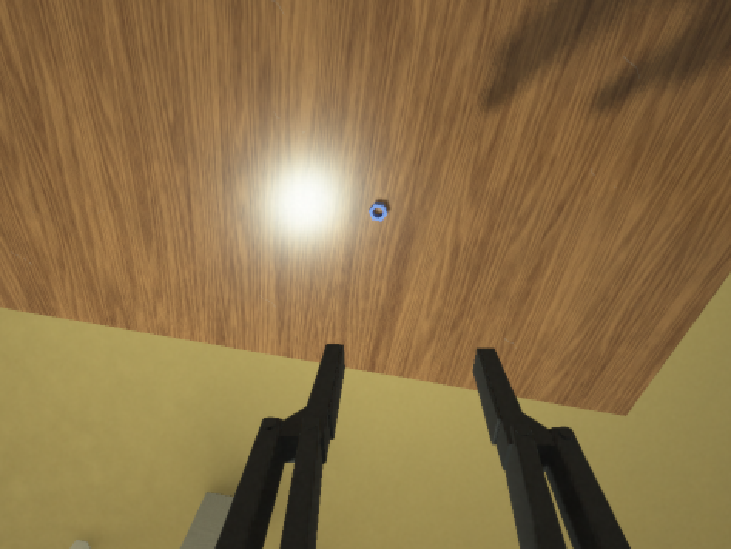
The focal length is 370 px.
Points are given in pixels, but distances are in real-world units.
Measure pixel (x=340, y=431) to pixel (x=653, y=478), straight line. 144.7 cm
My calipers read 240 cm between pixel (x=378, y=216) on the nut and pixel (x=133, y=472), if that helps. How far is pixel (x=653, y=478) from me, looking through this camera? 168.5 cm
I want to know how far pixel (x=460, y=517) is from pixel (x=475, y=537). 21.2 cm
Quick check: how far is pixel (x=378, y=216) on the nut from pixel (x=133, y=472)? 240 cm
